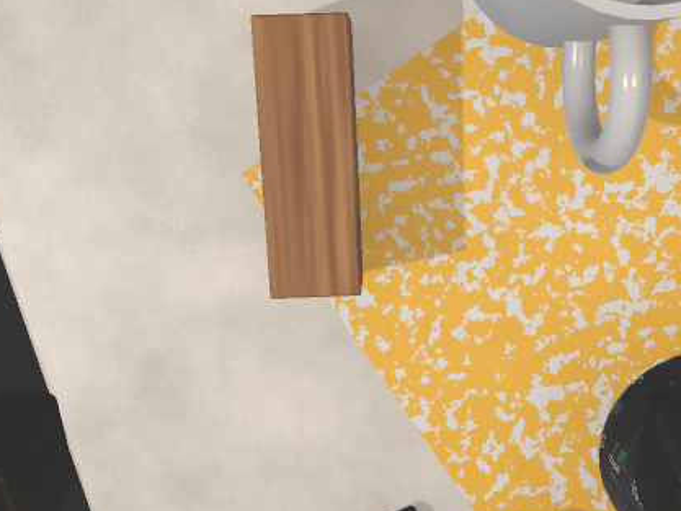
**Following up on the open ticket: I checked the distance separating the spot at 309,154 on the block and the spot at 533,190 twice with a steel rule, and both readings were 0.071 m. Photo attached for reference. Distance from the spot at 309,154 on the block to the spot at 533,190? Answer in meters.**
0.071 m.

